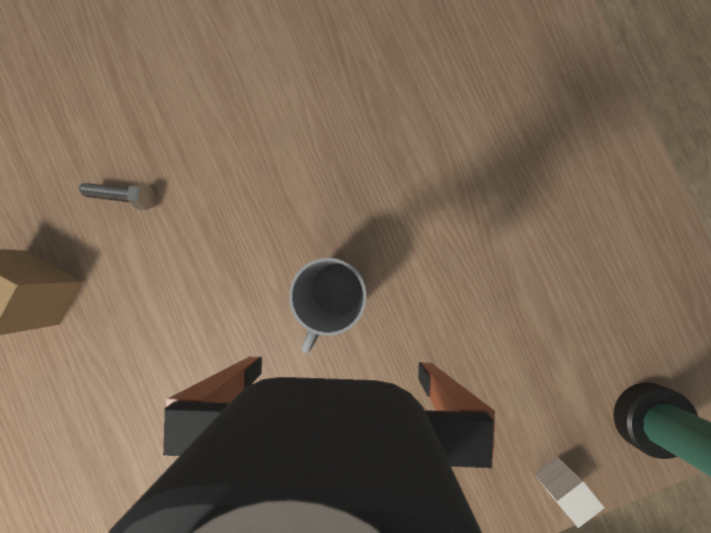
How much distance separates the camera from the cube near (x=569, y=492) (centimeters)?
29.5 centimetres
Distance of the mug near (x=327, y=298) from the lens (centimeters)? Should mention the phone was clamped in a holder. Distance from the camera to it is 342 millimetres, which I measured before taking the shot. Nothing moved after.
34.2 centimetres
